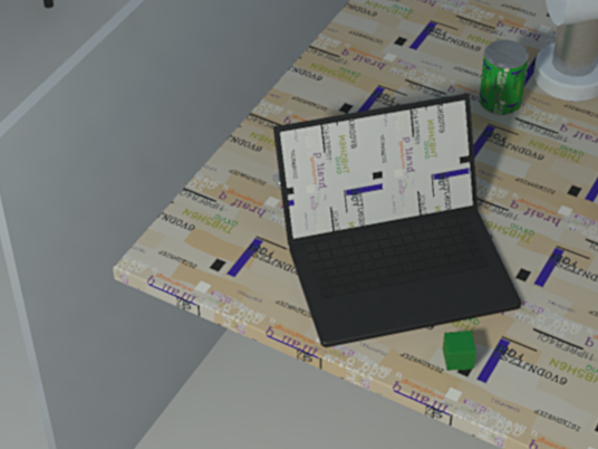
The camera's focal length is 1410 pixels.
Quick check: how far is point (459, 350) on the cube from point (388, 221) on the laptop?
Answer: 0.29m
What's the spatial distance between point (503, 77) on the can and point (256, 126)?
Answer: 0.42m
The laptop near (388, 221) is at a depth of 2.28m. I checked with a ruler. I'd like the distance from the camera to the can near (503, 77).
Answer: 2.42m
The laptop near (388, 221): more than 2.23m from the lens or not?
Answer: yes
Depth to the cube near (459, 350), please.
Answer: 2.06m
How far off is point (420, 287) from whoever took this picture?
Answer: 2.19m
